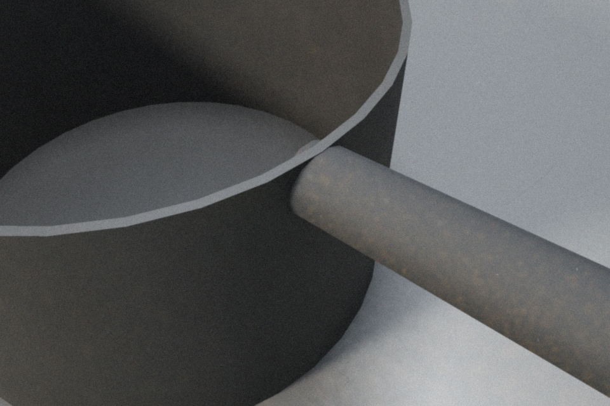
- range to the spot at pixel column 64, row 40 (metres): 0.309
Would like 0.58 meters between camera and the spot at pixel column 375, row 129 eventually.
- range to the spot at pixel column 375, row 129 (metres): 0.182
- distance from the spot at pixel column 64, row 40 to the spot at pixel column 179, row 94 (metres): 0.067
